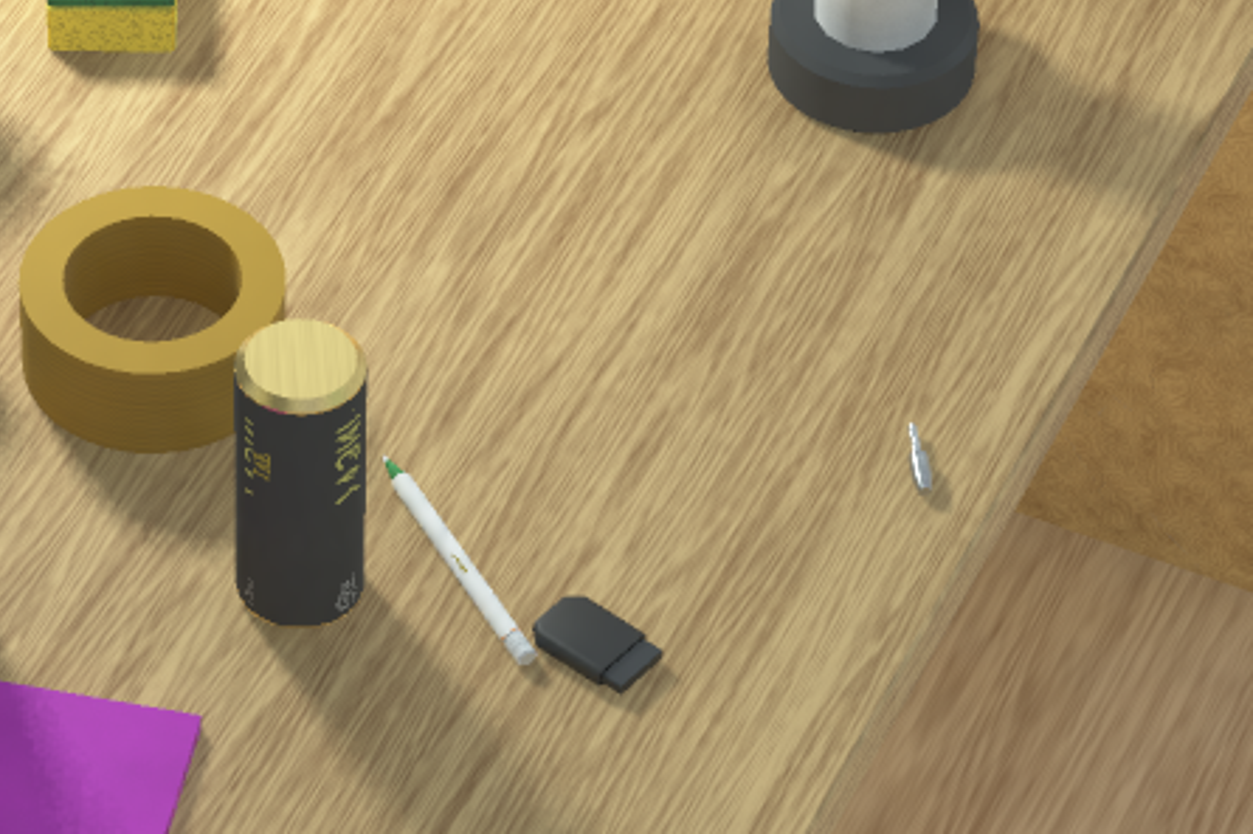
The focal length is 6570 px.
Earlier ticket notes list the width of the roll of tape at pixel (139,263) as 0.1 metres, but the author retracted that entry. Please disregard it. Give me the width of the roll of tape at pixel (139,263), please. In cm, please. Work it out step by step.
Depth ≈ 275.7 cm
Edges: (21, 319), (285, 319)
Span in pixels = 285 − 21 = 264 px
Physical span = depth × span in pixels / focal length = 275.7 × 264 / 6570 = 11.1 cm
